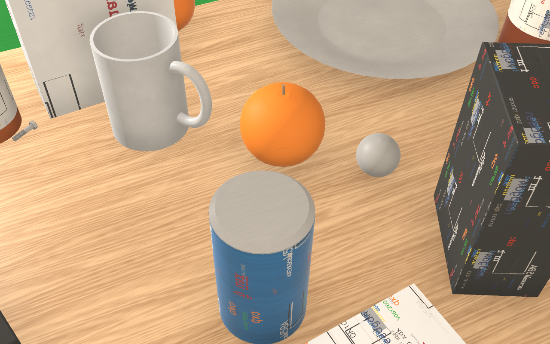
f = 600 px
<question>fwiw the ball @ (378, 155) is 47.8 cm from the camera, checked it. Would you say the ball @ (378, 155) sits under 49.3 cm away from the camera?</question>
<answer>Yes.</answer>
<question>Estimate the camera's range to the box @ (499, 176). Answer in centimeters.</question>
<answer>That's 34 cm.</answer>
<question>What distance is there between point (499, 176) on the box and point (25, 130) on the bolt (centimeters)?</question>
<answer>It comes to 40 cm.</answer>
